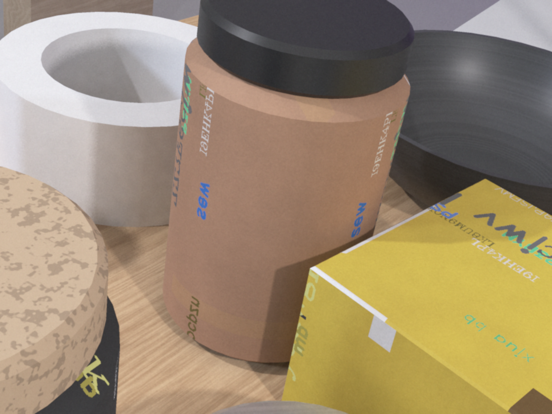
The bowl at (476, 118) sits 47 cm from the camera.
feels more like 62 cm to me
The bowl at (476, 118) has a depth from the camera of 47 cm.
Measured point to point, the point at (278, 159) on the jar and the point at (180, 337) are 9 cm apart.
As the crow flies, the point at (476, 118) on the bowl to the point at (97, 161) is 22 cm.
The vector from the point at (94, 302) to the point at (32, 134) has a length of 21 cm.
